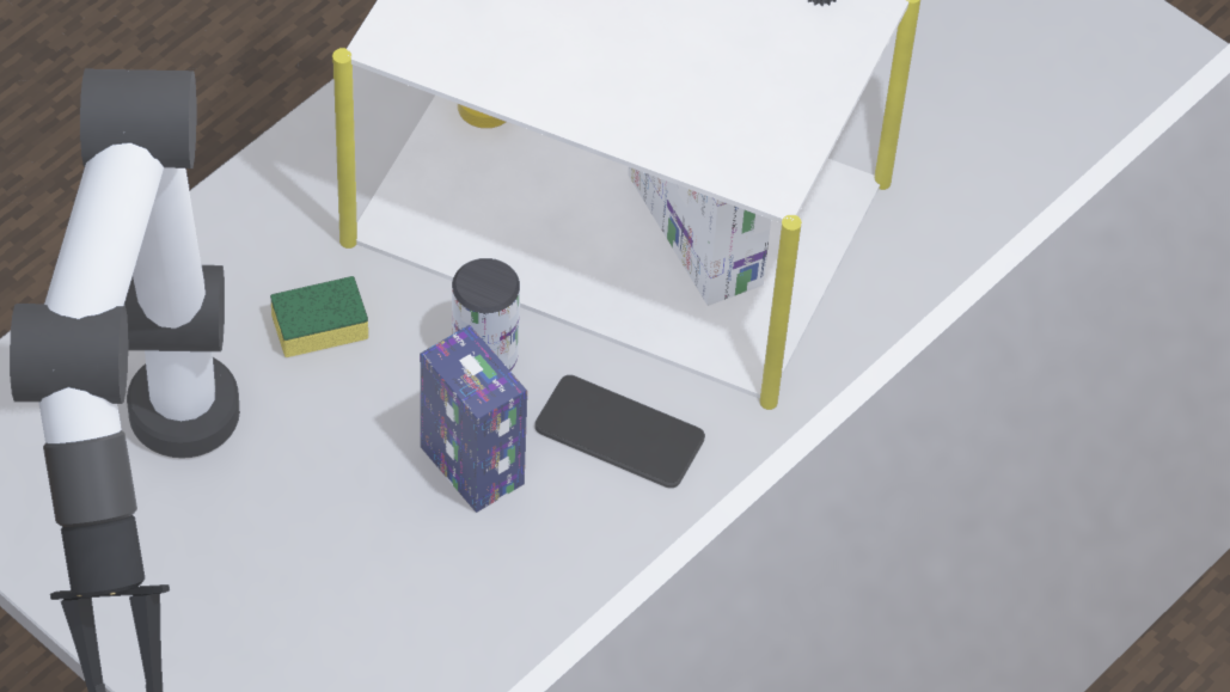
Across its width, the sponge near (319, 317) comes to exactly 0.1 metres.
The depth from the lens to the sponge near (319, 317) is 4.1 metres.
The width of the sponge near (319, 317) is 0.1 metres.
